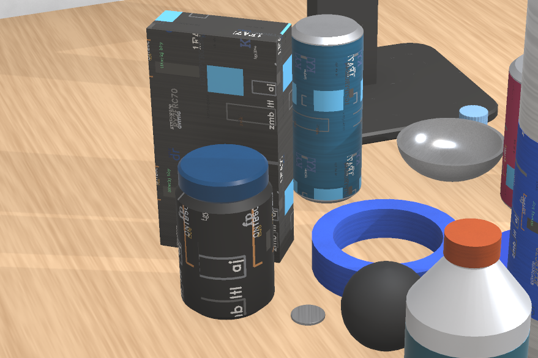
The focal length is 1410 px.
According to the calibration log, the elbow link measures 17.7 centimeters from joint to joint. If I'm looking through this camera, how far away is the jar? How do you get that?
Real size ~ 6.1 cm
Opposite edges: (178, 233), (273, 230)
Size in pixels = sqrt((273 - 178)**2 + (233 - 230)**2) = 95 px
Depth = focal length * real size / size in pixels = 1410 * 6.1 / 95 = 90.5 cm
